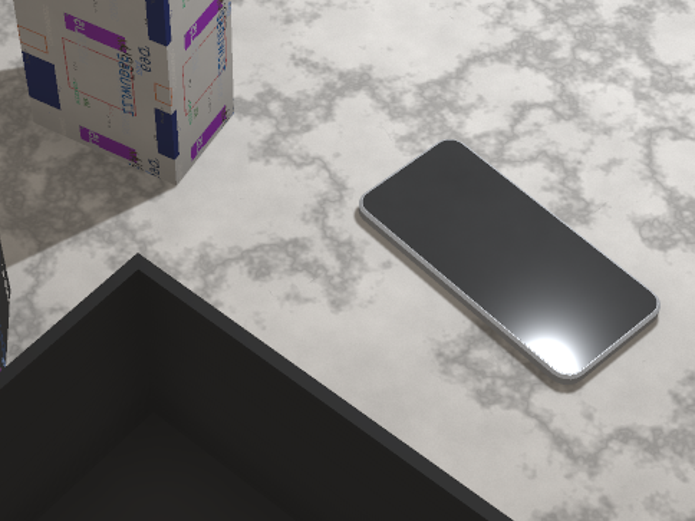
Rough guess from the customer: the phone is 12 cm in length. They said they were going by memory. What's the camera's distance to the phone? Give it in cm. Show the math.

True size ≈ 15.8 cm
Endpoints: (402, 166), (618, 349)
Size in pixels = √((618 − 402)² + (349 − 166)²) = 283 px
Focal length ≈ 1680 px
Distance = focal length × true size / size in pixels = 1680 × 15.8 / 283 = 93.8 cm
